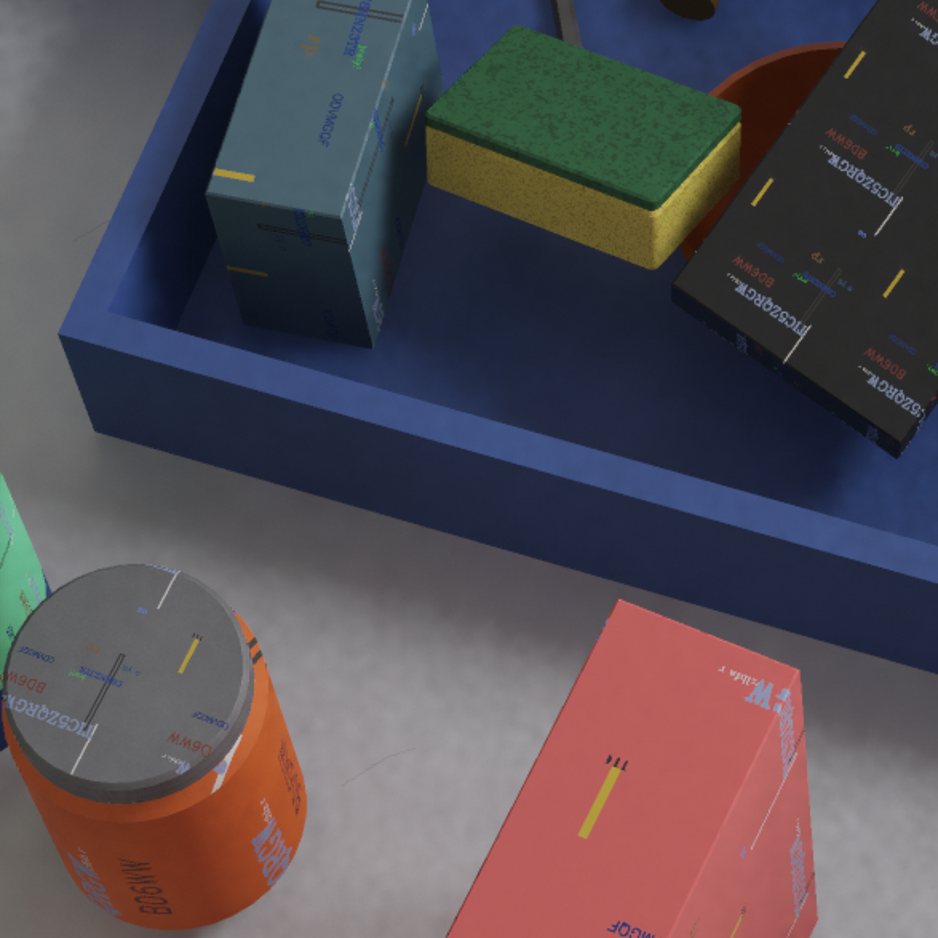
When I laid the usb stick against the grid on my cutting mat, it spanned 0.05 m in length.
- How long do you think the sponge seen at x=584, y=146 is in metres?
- approximately 0.11 m
